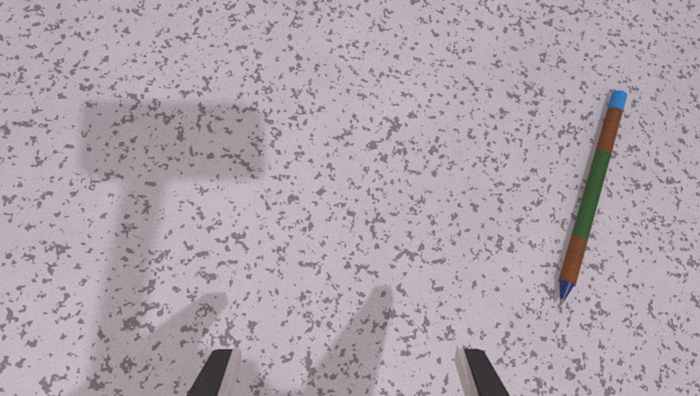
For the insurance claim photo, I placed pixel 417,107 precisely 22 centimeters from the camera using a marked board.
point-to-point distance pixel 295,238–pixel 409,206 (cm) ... 5
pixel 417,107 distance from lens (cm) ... 22
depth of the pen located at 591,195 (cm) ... 21
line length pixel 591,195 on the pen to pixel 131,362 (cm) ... 21
